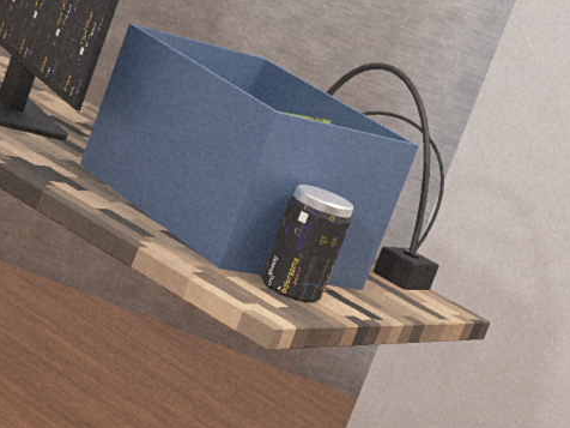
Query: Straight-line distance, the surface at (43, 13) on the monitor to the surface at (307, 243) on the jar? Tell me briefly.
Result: Roughly 0.64m.
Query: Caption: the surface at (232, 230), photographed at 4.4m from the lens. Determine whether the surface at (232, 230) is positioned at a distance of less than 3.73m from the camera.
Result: No
